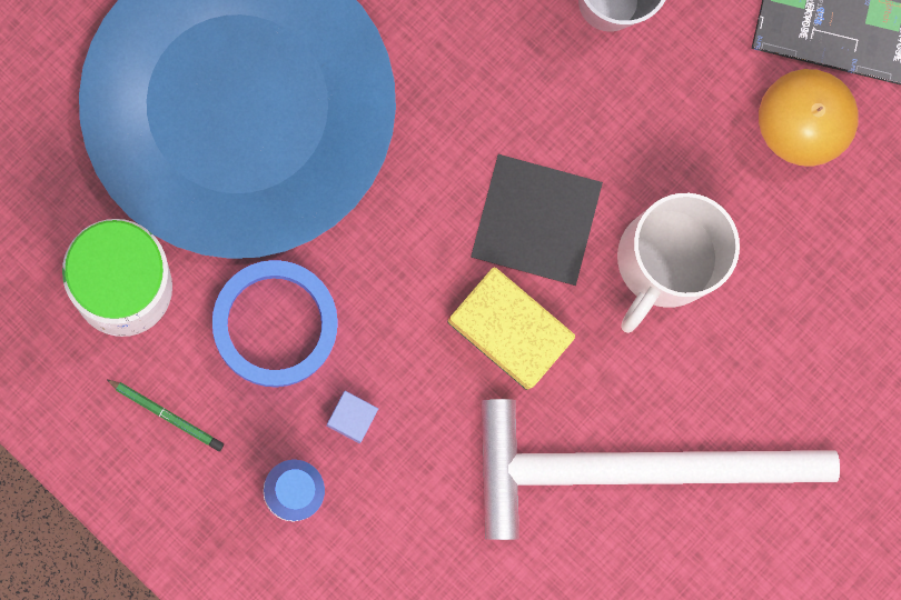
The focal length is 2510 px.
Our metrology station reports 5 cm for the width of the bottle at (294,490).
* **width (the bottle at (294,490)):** 5 cm
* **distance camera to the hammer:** 216 cm
